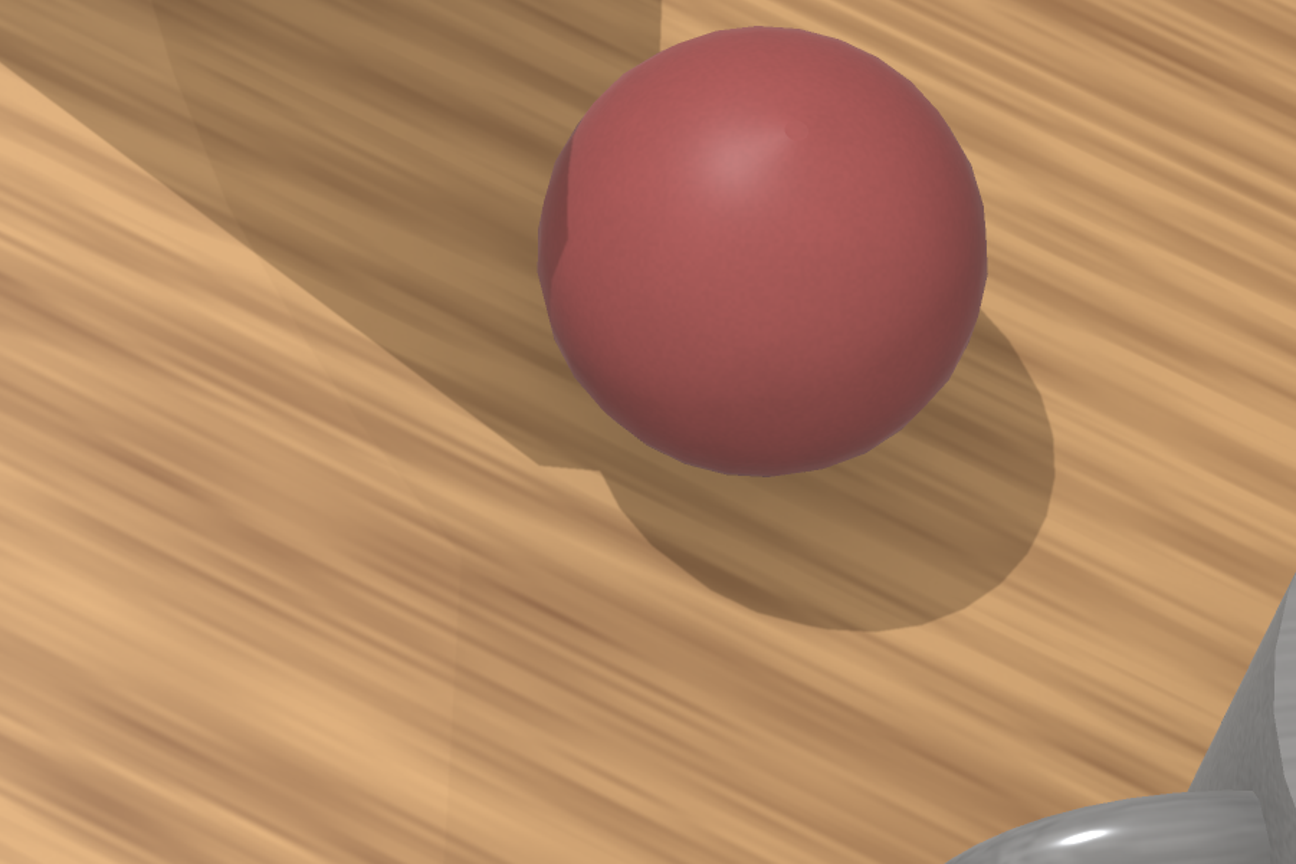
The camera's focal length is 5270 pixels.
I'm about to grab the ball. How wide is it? Approximately 5.3 centimetres.
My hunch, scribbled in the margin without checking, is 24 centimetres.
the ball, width That'd be about 5.3 centimetres.
